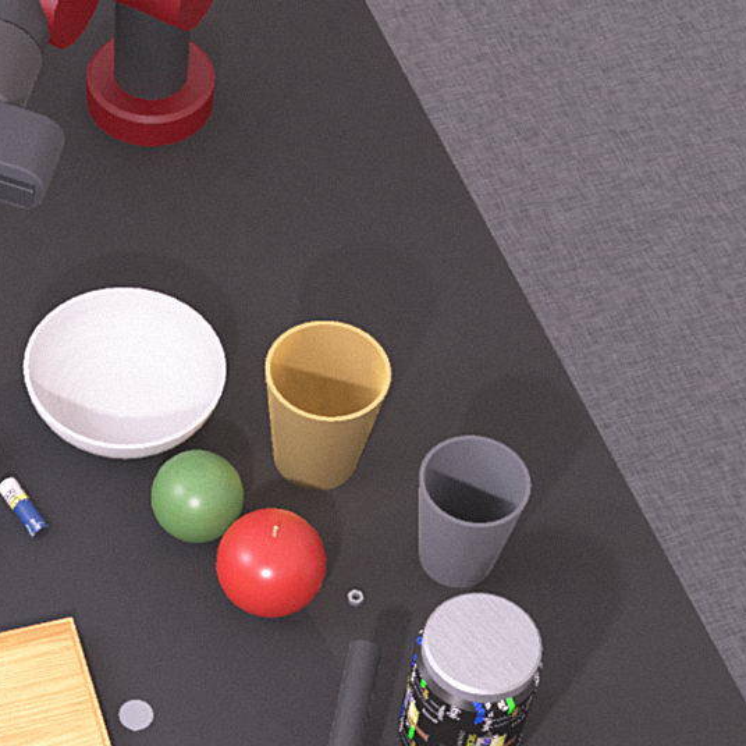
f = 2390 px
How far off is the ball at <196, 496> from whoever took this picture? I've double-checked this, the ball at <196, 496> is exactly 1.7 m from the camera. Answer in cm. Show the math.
Depth = 170.0 cm (your figure)
There's nothing to calculate: the depth is 170.0 cm.
